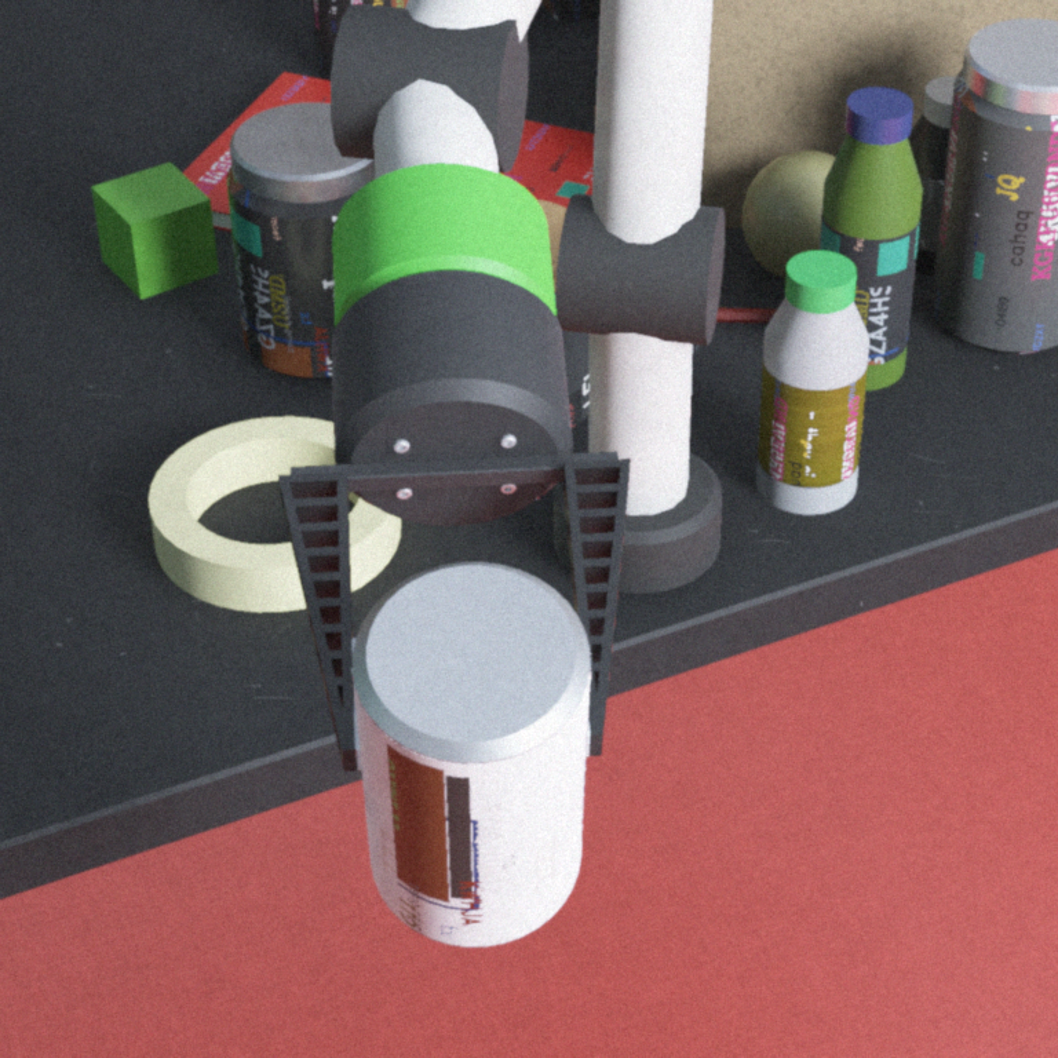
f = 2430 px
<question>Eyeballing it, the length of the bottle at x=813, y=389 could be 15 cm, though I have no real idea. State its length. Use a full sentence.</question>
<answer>Along its longest axis, the bottle at x=813, y=389 measures 12.2 cm.</answer>
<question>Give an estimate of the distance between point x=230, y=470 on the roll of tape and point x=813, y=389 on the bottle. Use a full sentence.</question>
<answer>From point x=230, y=470 on the roll of tape to point x=813, y=389 on the bottle it is 26.5 cm.</answer>
